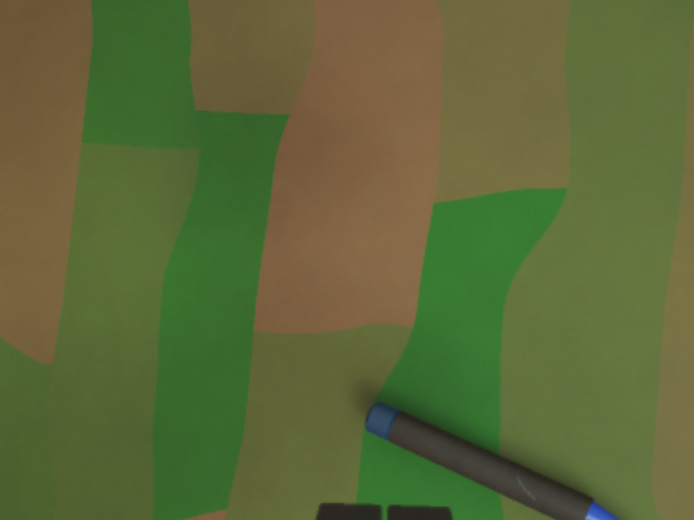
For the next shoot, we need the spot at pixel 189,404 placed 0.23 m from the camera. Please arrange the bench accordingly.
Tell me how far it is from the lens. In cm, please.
27.7 cm

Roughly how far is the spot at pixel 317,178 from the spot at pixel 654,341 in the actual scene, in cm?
11.7 cm

